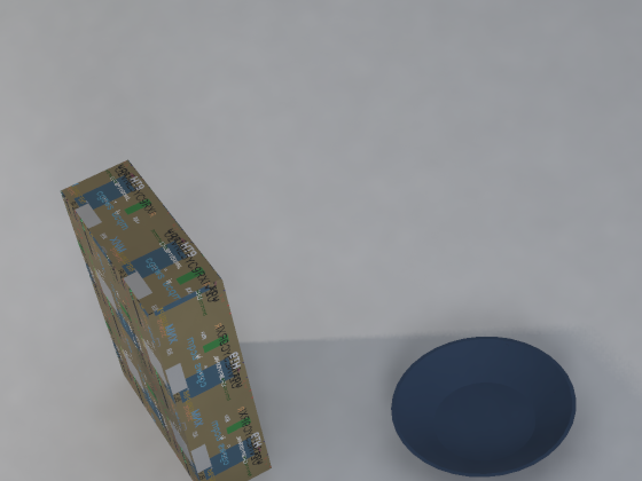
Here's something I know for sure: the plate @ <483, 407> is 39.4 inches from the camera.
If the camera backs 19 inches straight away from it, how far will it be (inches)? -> 58.4 inches
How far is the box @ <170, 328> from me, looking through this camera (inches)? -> 34.3 inches
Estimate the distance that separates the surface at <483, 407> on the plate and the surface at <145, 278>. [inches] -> 10.3 inches
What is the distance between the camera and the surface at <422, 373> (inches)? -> 39.9 inches
